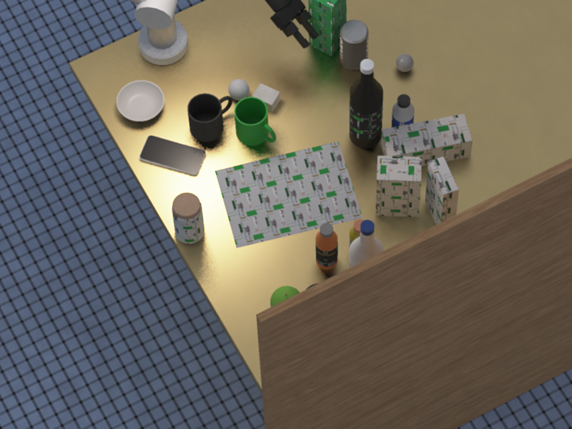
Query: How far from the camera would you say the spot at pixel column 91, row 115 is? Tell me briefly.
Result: Maybe 577 centimetres.
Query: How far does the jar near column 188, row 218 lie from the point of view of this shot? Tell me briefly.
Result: Approximately 466 centimetres.
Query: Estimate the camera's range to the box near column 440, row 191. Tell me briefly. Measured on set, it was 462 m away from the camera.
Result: It looks closer to 462 centimetres, so I'd double-check that 462 m.
